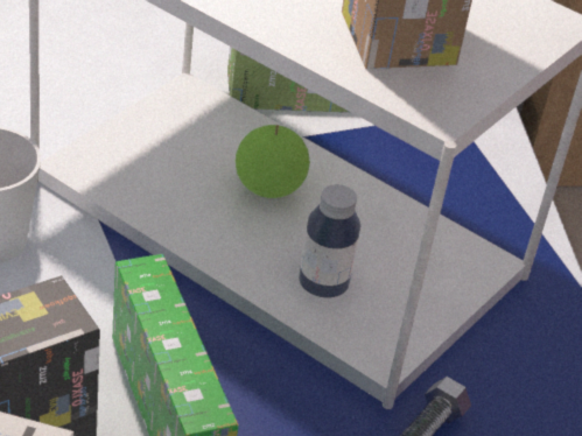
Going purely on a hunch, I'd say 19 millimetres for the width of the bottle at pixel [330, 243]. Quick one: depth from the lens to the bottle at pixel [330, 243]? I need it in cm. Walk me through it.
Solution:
True span: about 4.2 cm
Opposite edges: (306, 236), (355, 245)
Span in the image = sqrt((355 - 306)^2 + (245 - 236)^2) = 50 px
Focal length: about 1450 px
Distance = focal length * true span / span in the image = 1450 * 4.2 / 50 = 121.8 cm
